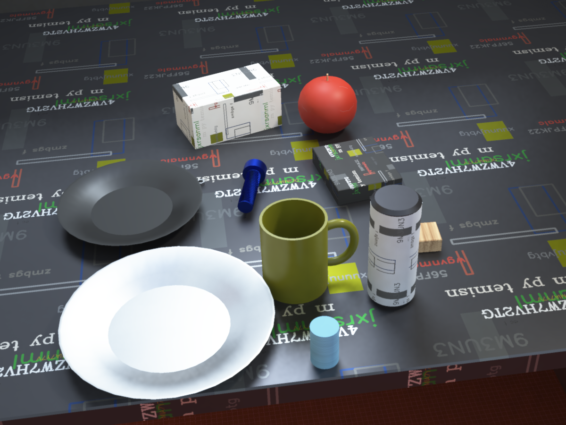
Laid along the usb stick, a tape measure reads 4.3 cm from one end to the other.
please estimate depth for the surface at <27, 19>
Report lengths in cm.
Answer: Its depth is about 157.6 cm.
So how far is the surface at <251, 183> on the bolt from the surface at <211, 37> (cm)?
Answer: Approximately 49.1 cm.
